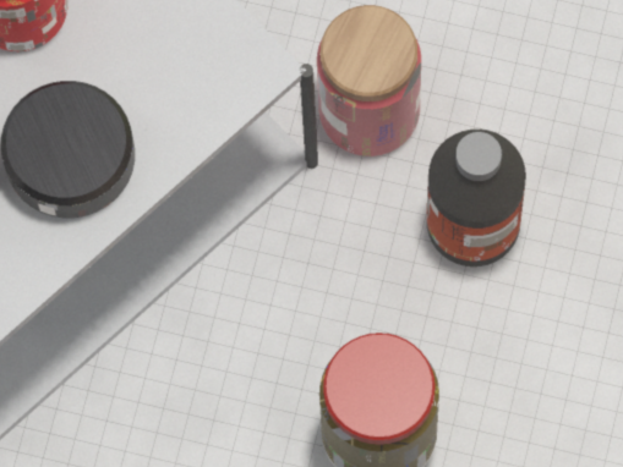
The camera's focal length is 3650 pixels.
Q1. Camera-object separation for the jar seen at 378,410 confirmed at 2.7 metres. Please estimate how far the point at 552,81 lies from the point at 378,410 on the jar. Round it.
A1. roughly 0.4 metres

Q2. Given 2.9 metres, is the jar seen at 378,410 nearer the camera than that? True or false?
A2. true

